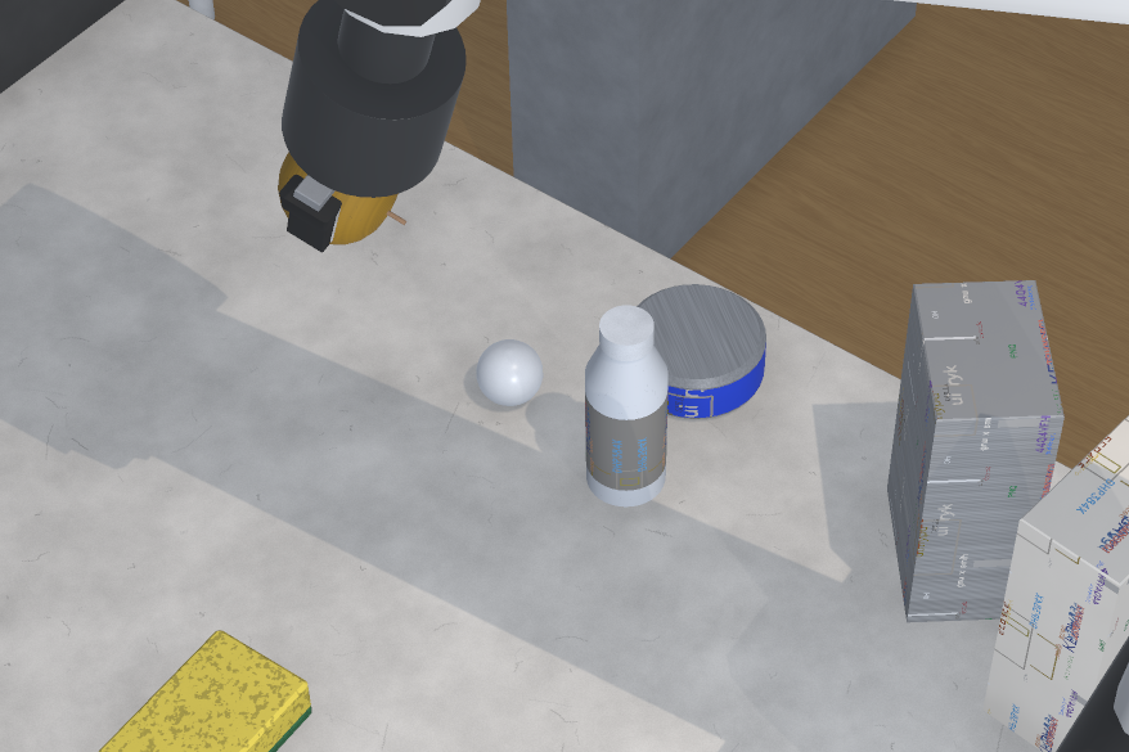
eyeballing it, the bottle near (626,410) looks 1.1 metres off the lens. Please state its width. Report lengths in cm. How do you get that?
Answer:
Distance ≈ 141.5 cm
Opposite edges: (585, 405), (666, 405)
Size in the image = 666 - 585 = 81 px
Focal length ≈ 2540 px
Real size = distance × size in the image / focal length = 141.5 × 81 / 2540 = 4.5 cm
